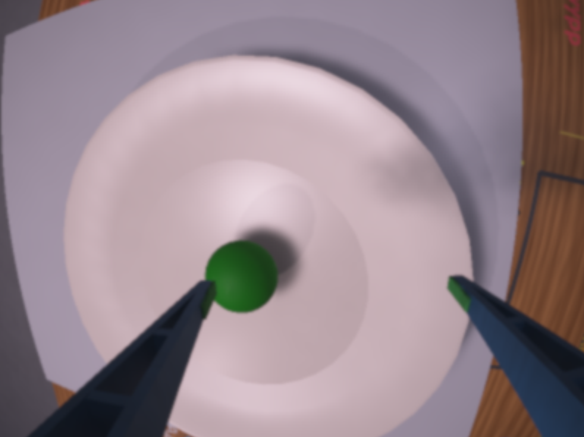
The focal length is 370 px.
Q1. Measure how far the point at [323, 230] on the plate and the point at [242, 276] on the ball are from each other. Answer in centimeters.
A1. The point at [323, 230] on the plate and the point at [242, 276] on the ball are 5.3 cm apart.

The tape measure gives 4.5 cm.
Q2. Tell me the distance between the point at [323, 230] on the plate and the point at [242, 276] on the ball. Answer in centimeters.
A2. A straight line from the point at [323, 230] on the plate to the point at [242, 276] on the ball would be 4.5 cm long.

